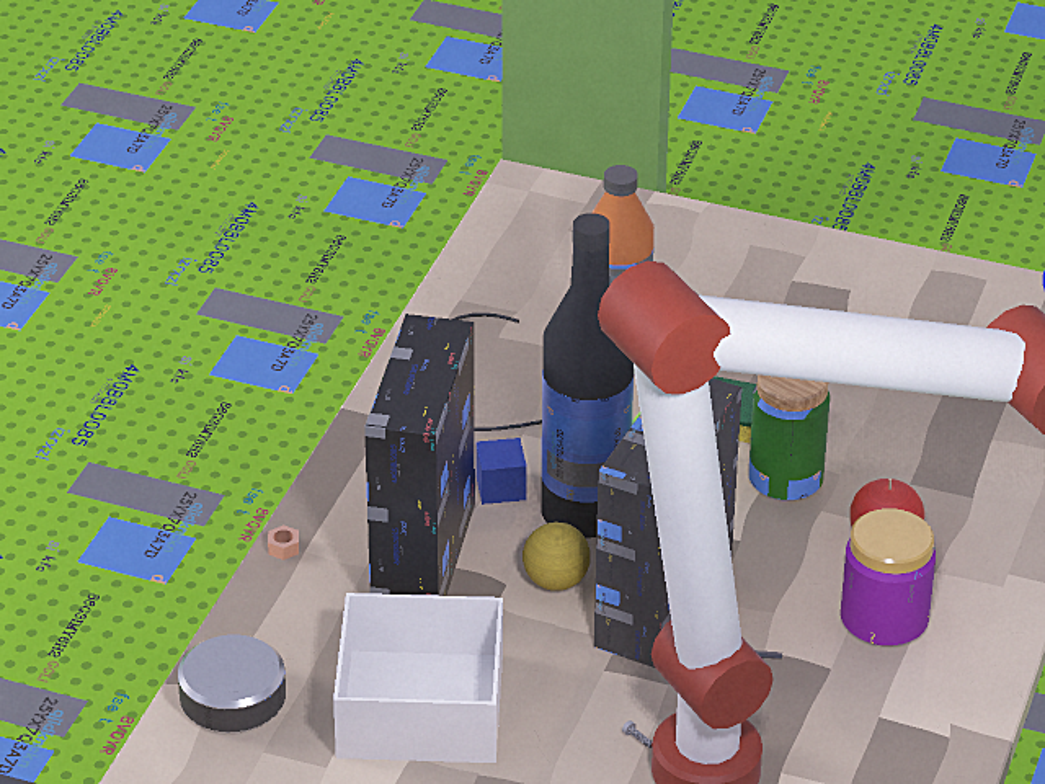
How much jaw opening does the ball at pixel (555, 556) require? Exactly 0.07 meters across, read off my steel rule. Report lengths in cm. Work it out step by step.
Real size ≈ 7.0 cm (from the question)
No estimate is needed, so the answer is 7.0 cm.
